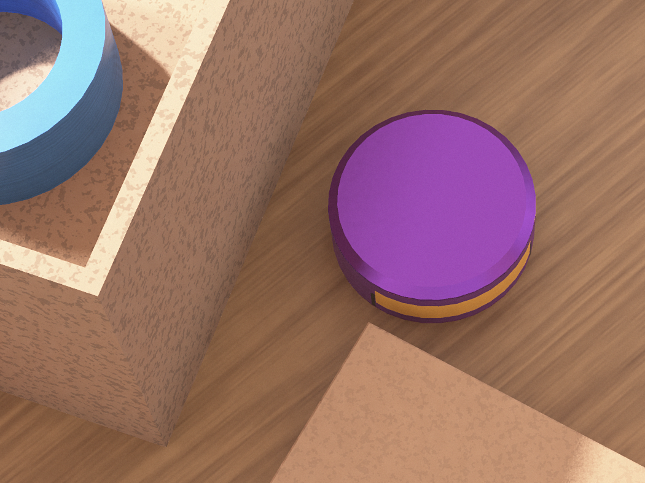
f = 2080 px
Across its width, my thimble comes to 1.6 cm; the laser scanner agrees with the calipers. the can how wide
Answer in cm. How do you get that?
Depth ≈ 84.6 cm
Edge pixels: (328, 216), (535, 216)
Size in pixels = 535 − 328 = 207 px
Physical size = depth × size in pixels ÷ focal length = 84.6 × 207 ÷ 2080 = 8.4 cm
